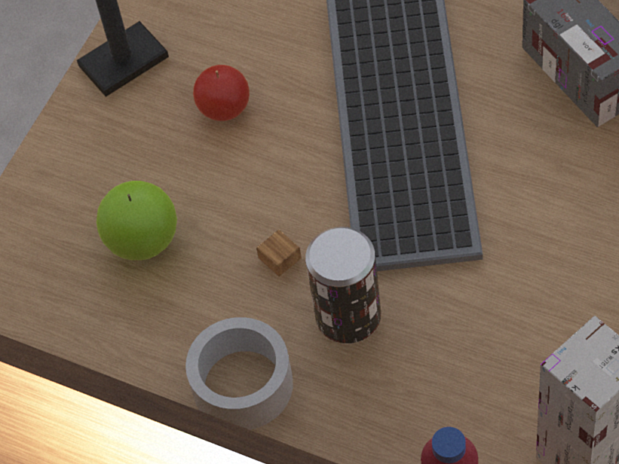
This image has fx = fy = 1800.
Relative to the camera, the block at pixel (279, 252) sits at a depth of 6ft.
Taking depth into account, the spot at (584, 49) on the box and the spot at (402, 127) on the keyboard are 0.7ft apart.
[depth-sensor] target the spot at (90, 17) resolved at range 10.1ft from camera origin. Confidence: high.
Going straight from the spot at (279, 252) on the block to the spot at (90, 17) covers 4.4ft.
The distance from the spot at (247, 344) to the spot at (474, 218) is 0.9ft.
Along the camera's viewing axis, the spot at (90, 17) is 10.1ft out.
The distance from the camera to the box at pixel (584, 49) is 6.1ft.
